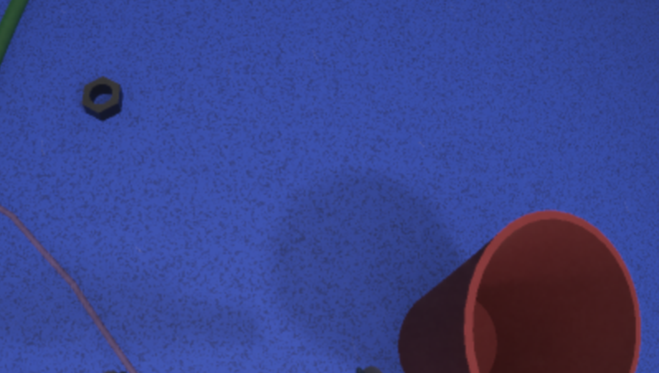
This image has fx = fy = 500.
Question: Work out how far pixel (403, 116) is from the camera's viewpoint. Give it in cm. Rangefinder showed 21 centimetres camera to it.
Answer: It's 21 centimetres away.

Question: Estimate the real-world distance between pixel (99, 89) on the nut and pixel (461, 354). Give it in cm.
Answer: It comes to 16.1 centimetres.

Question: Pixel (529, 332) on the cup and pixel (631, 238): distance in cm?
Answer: 9.9 centimetres

